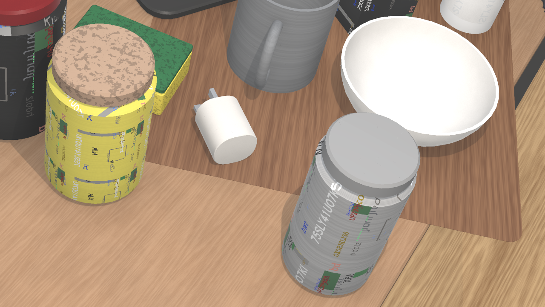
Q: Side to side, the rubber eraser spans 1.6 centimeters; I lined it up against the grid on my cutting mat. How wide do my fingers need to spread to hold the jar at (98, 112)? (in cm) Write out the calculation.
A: Distance from the camera ≈ 74.5 cm
Opposite edges: (46, 112), (151, 115)
Apparent size = √((151 − 46)² + (115 − 112)²) = 105 px
Focal length ≈ 970 px
Actual size = distance from the camera × apparent size ÷ focal length = 74.5 × 105 ÷ 970 = 8.1 cm
